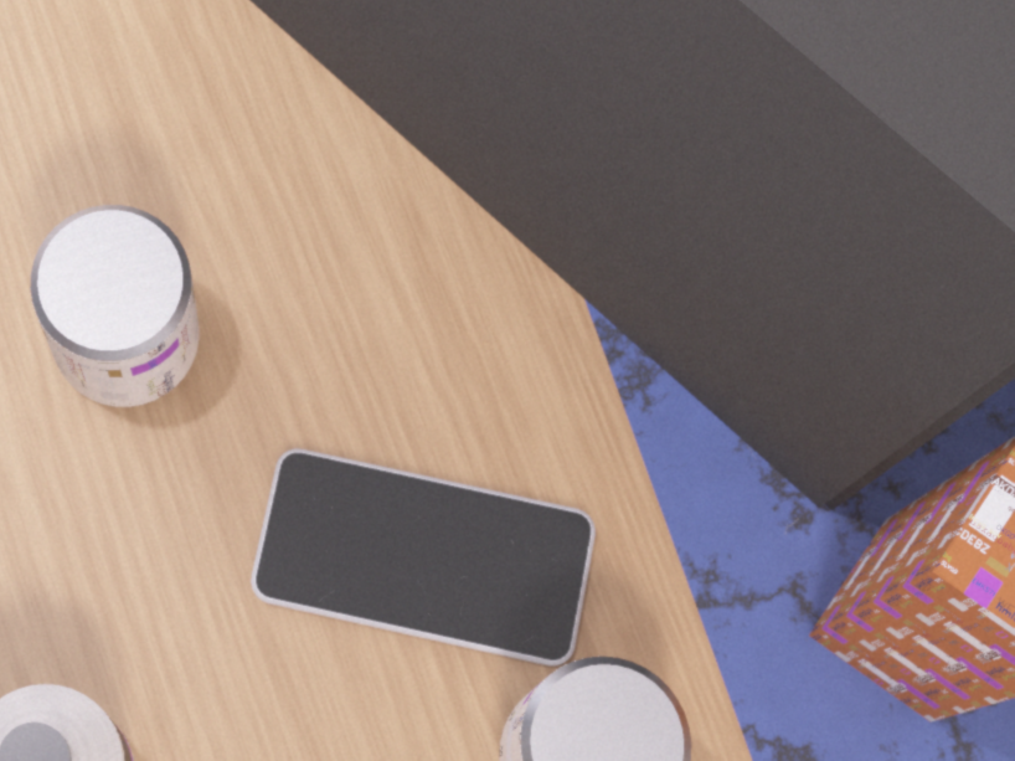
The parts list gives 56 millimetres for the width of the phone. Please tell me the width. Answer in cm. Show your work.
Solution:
Real span = 5.6 cm (given)
There's nothing to calculate: the width is 5.6 cm.
